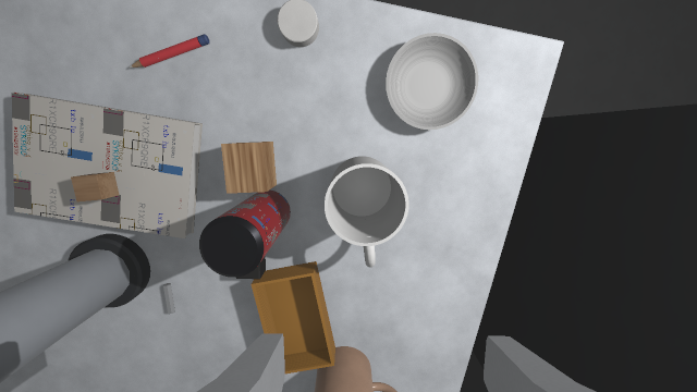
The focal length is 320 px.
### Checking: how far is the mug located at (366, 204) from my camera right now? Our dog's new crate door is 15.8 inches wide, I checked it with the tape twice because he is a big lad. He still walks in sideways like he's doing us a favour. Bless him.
15.2 inches or so.

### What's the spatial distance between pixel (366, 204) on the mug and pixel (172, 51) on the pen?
Estimated: 10.7 inches.

